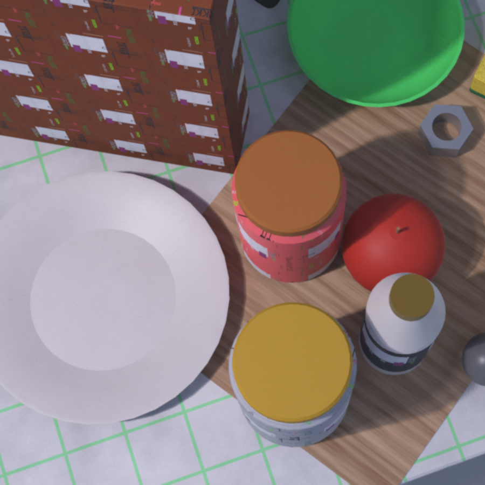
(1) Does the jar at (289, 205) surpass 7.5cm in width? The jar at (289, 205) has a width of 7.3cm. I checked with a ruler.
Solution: No
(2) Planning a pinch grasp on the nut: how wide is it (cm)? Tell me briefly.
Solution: 3.6cm wide.
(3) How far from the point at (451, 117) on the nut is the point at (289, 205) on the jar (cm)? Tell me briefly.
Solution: It comes to 20.6cm.
